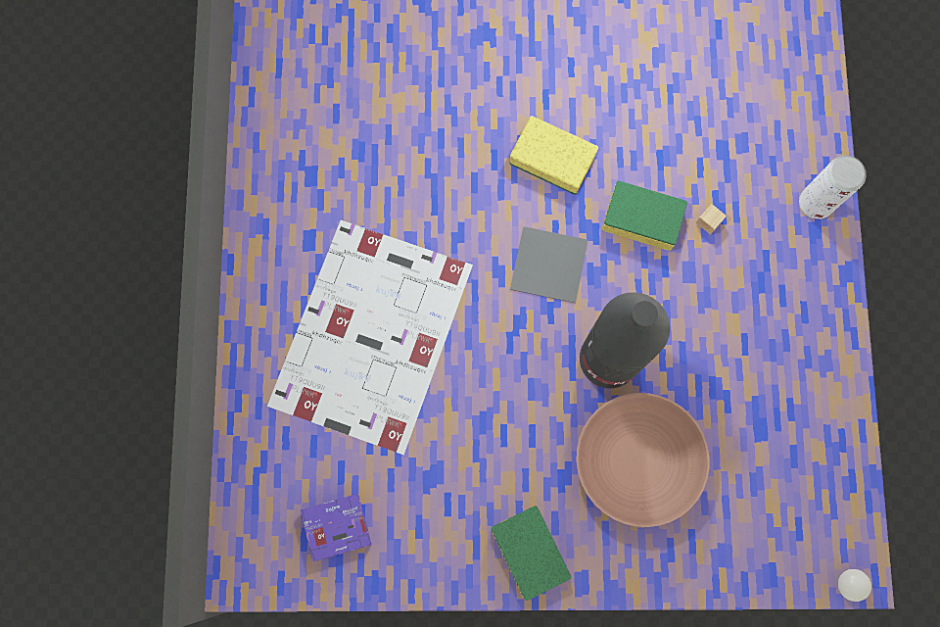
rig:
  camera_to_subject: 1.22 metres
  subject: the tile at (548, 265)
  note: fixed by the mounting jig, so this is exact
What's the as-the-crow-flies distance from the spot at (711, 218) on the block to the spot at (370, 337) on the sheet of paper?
Roughly 0.43 metres.

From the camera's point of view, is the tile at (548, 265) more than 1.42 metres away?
No.

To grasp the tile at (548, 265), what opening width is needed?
Roughly 0.08 metres.

